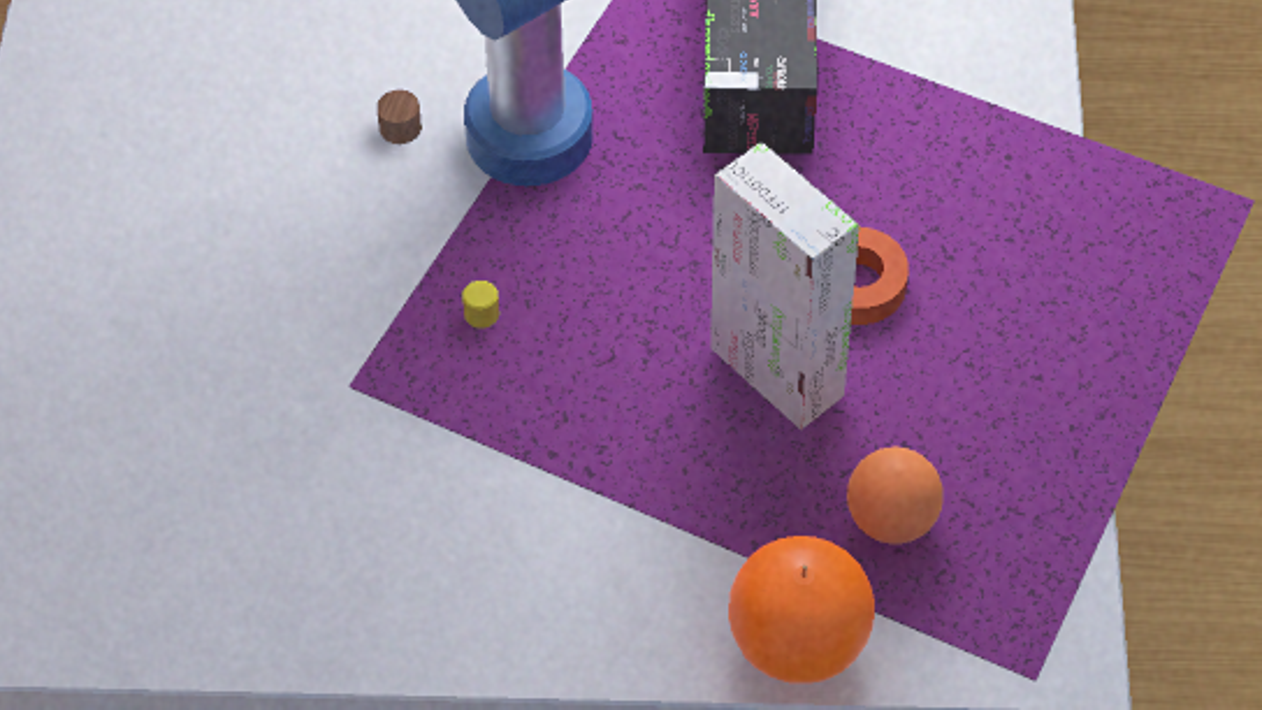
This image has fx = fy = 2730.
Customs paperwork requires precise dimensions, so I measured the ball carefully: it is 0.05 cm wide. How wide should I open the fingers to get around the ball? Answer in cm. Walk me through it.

0.05 cm can't be right, so I'll go by the picture.
Distance from the camera ~ 159.5 cm
Opposite edges: (853, 517), (936, 475)
Size in the image = sqrt((936 - 853)**2 + (517 - 475)**2) = 93 px
Physical size = distance from the camera * size in the image / focal length = 159.5 * 93 / 2730 = 5.4 cm
